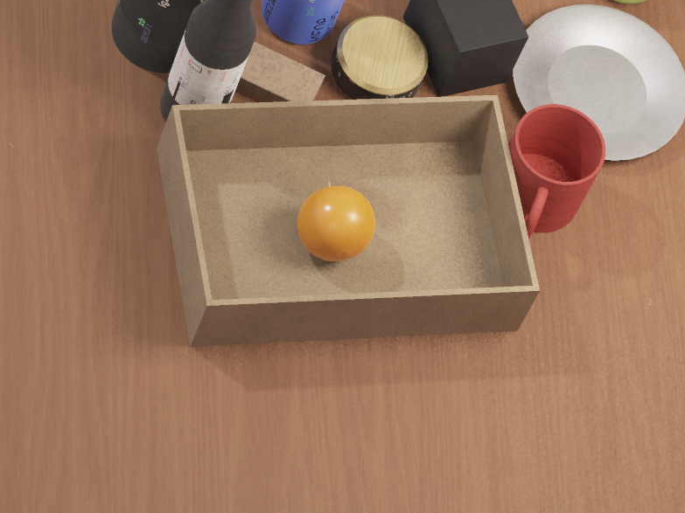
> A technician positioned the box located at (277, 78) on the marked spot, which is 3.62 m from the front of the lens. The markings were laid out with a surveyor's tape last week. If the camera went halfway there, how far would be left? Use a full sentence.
Going by the figure you gave, it's 1.81 m.
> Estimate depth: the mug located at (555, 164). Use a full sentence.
In camera coordinates, the mug located at (555, 164) has a depth of 3.67 m.
